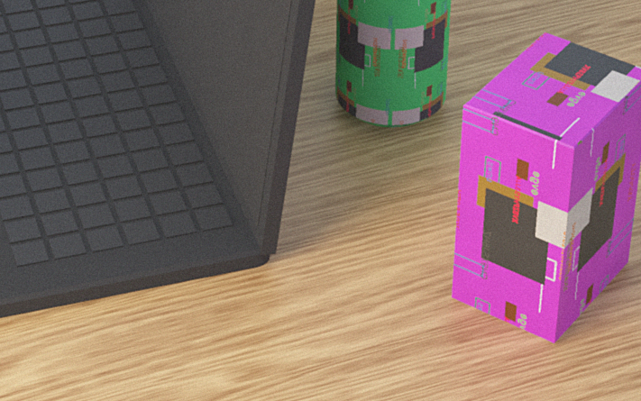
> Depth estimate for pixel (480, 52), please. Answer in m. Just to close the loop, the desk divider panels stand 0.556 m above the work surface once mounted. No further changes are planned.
1.201
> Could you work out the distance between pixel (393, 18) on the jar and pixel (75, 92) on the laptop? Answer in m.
0.186
